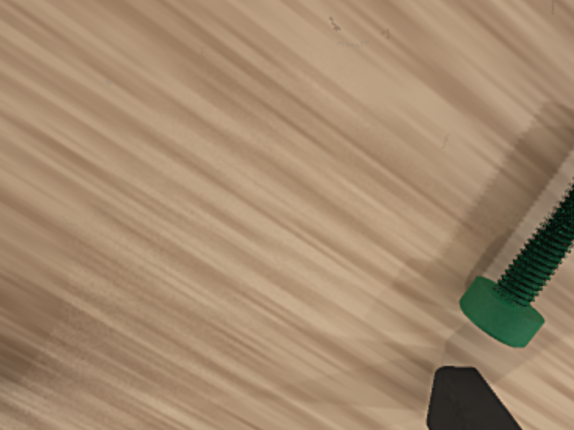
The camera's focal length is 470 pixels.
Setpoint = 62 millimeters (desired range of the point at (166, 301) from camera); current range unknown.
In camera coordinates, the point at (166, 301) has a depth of 106 millimeters.
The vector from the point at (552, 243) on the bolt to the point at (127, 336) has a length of 93 millimeters.
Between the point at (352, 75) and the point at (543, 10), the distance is 37 millimeters.
